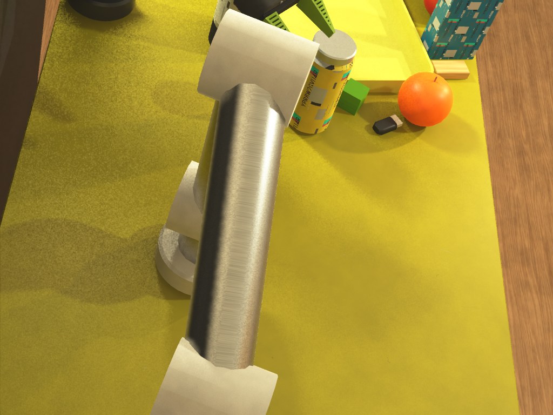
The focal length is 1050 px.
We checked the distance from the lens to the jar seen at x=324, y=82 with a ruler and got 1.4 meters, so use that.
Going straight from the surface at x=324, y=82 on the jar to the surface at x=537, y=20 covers 1.79 meters.
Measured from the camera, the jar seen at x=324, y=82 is 1.4 meters away.
